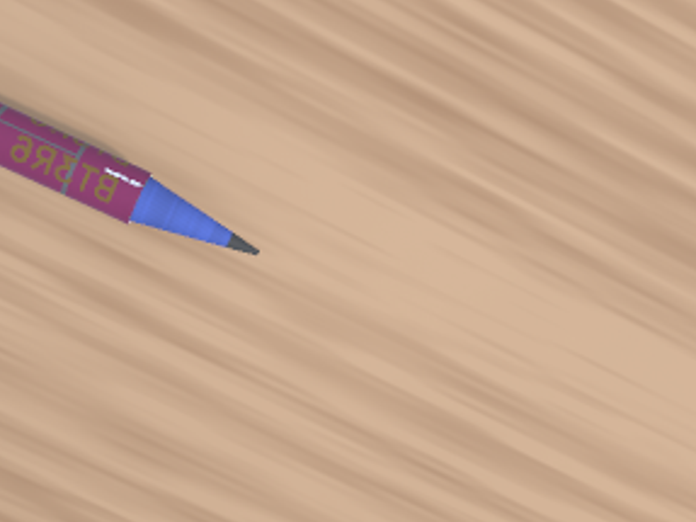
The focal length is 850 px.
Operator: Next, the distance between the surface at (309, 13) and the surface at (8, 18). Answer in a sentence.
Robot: I'd say 7.3 centimetres.
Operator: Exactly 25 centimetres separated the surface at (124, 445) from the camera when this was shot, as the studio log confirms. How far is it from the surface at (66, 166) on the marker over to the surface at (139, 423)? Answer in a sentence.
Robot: I get 8.1 centimetres.
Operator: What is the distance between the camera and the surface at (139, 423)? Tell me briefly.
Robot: 24.9 centimetres from the camera.
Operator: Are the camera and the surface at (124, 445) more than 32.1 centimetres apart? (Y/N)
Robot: N
